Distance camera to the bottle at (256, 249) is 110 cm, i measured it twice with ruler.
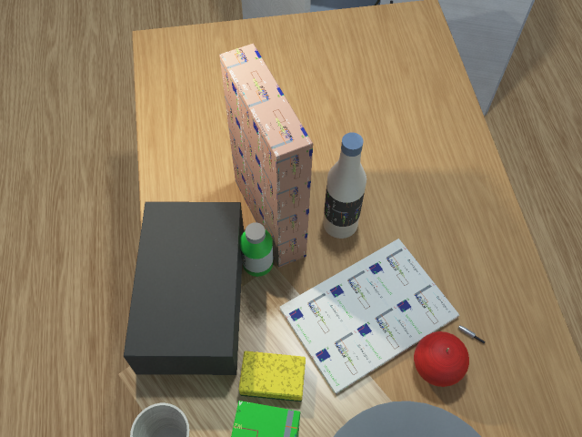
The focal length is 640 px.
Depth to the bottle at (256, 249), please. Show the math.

Distance = 110.0 cm, as given
No estimate is needed, so the answer is 110.0 cm.
